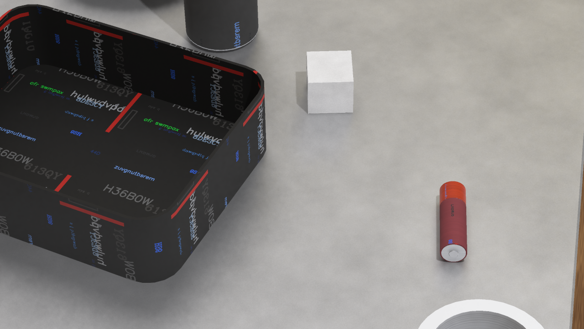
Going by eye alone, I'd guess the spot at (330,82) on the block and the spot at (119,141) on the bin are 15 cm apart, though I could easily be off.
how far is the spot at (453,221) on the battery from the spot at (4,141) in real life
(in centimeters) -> About 39 cm
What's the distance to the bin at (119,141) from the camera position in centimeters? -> About 131 cm
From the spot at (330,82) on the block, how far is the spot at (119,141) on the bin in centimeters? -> About 18 cm
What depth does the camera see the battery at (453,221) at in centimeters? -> About 121 cm
